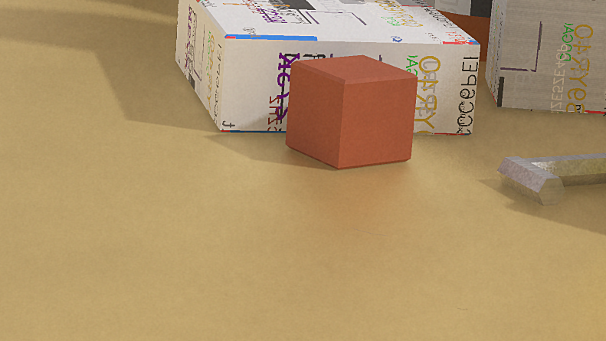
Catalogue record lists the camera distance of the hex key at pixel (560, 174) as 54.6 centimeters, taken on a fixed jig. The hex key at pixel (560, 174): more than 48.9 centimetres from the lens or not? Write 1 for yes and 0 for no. 1
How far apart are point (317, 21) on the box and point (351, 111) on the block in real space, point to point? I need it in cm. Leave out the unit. 6.2
